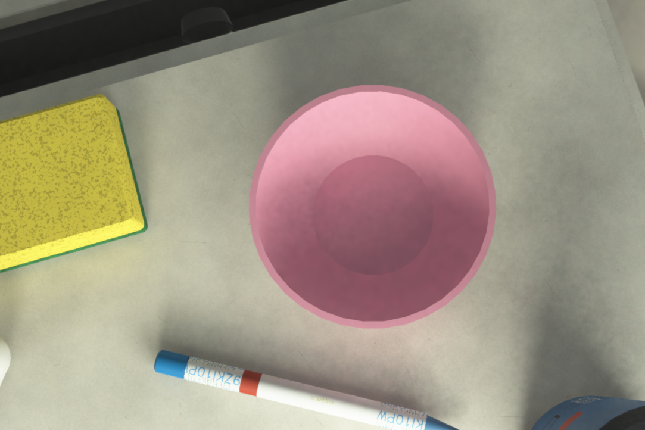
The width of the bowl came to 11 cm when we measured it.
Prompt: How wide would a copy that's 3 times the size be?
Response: That comes to 33 cm.

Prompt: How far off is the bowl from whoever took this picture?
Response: The distance between the lens and the bowl is 46.3 cm.

